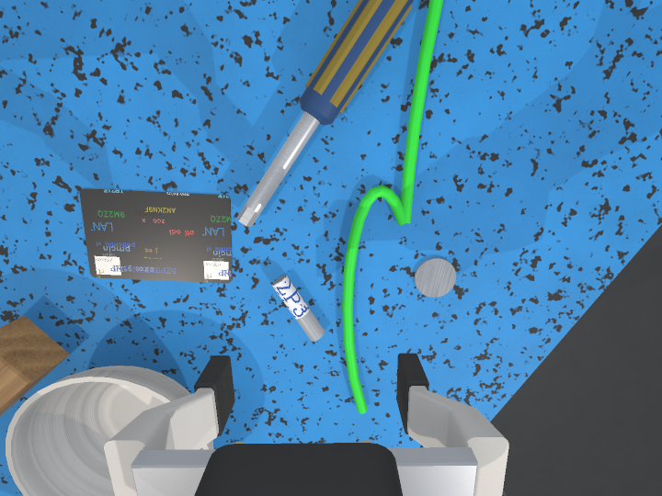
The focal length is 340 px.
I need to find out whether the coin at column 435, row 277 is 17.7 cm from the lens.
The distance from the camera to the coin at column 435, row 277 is 21 cm.
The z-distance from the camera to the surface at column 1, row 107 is 18.6 cm.
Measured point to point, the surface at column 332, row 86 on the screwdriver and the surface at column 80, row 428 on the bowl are 26.2 cm apart.
